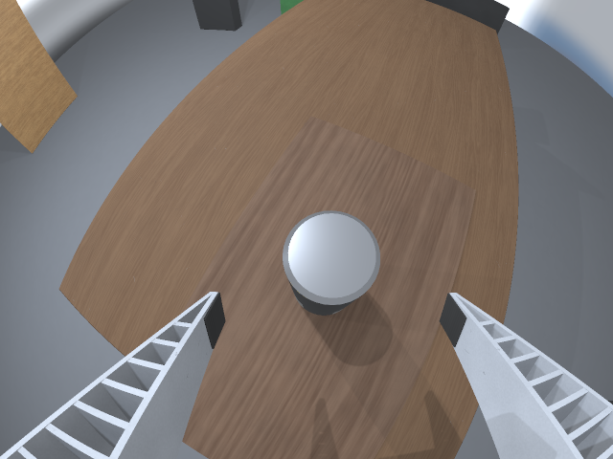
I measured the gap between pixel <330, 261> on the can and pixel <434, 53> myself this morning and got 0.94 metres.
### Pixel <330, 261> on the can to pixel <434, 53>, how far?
A straight line from pixel <330, 261> on the can to pixel <434, 53> would be 0.94 metres long.

